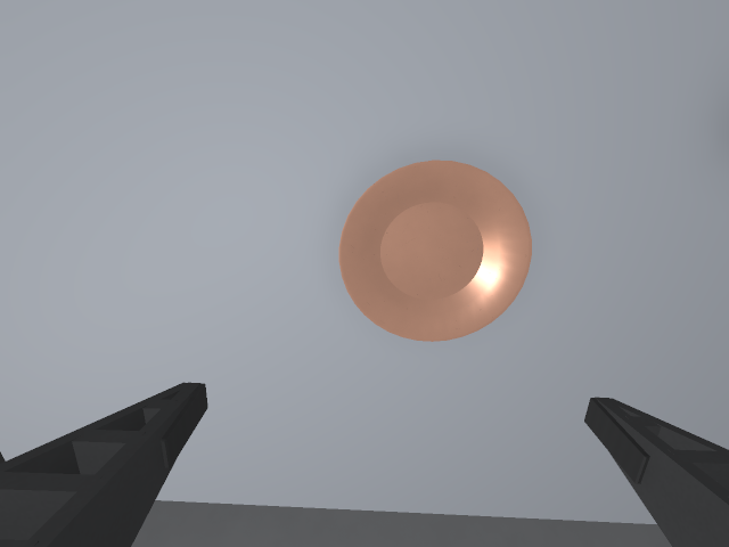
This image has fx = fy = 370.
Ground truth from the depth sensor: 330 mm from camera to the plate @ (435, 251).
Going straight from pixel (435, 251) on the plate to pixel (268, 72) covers 203 mm.
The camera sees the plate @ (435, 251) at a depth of 330 mm.
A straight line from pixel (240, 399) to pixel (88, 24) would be 372 mm long.
